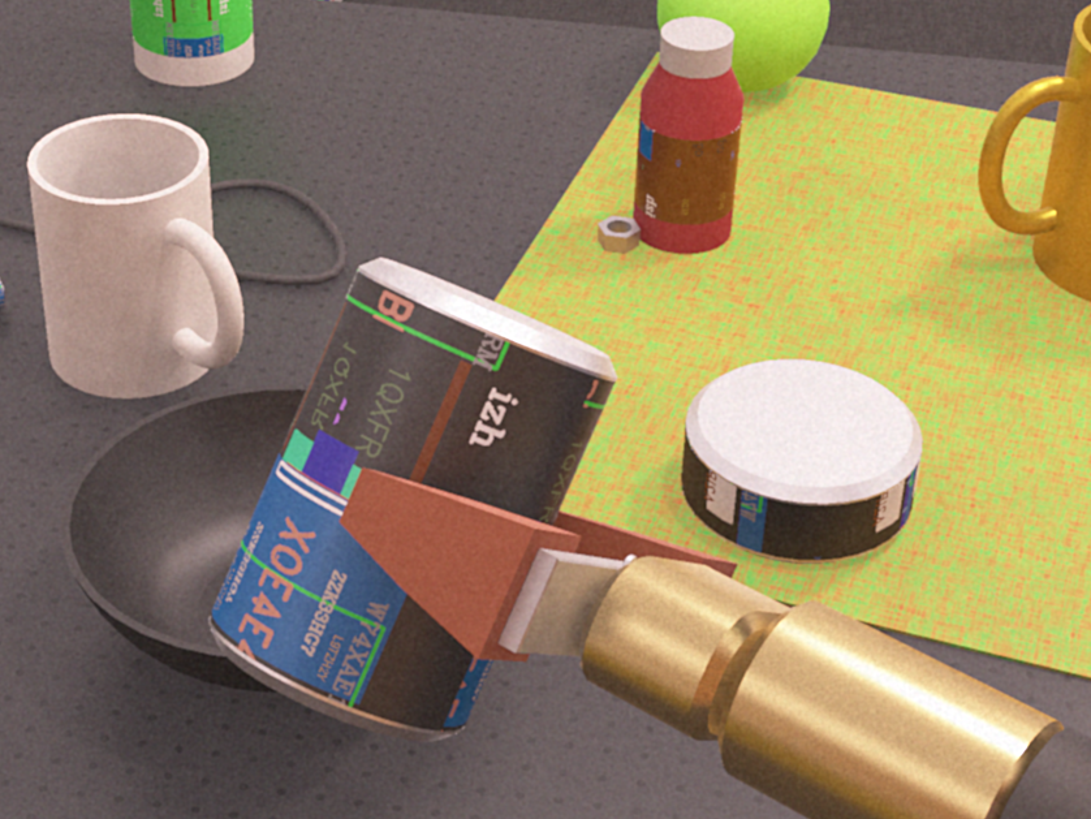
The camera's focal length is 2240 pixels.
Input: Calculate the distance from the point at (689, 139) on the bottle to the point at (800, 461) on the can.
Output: approx. 19 centimetres
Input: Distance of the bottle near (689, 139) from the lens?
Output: approx. 93 centimetres
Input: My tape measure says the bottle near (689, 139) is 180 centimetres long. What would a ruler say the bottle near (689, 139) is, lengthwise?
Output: 180 centimetres can't be right. It looks like about 10 centimetres.
